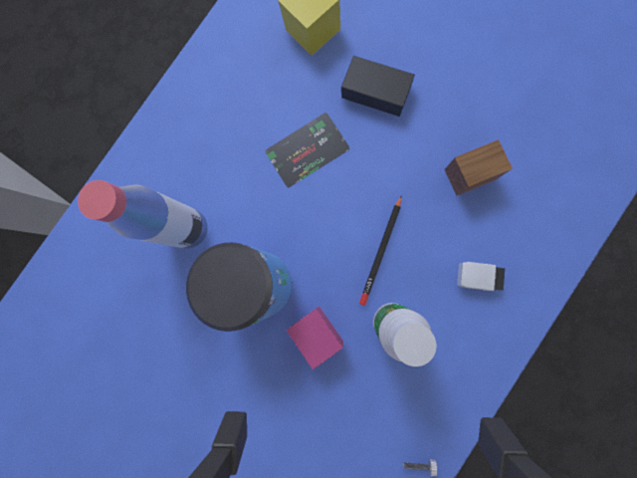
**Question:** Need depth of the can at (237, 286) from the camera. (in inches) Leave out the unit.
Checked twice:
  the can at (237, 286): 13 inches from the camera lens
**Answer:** 13

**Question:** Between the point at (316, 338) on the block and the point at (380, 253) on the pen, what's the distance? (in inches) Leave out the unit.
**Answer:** 5

